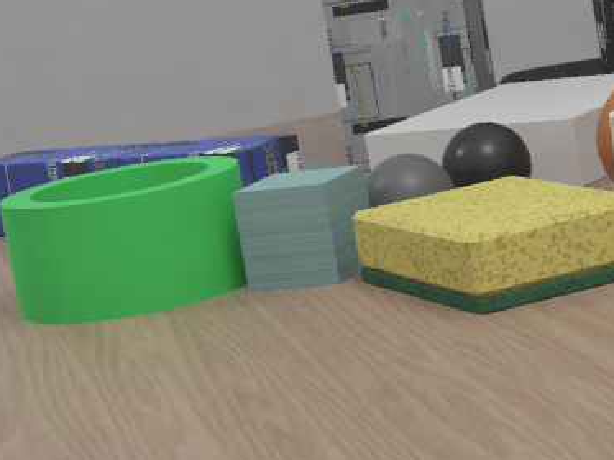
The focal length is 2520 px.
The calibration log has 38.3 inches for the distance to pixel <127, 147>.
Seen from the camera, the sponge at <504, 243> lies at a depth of 27.1 inches.
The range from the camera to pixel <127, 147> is 38.3 inches.
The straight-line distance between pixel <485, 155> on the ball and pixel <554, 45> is 109 inches.
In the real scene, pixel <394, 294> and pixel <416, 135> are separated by 6.9 inches, point to point.
